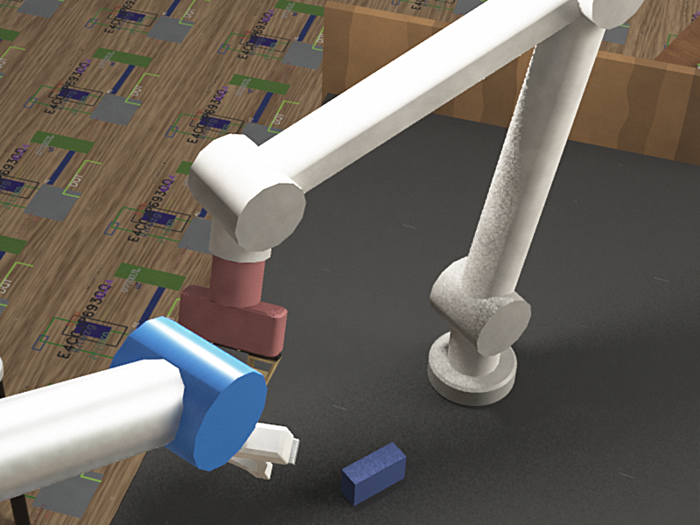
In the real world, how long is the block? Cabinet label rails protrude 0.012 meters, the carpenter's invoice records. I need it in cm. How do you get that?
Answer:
Depth ≈ 181.1 cm
Edge pixels: (341, 491), (405, 455)
Apparent size = √((405 − 341)² + (491 − 455)²) = 73 px
Focal length ≈ 1420 px
Actual size = depth × apparent size ÷ focal length = 181.1 × 73 ÷ 1420 = 9.3 cm
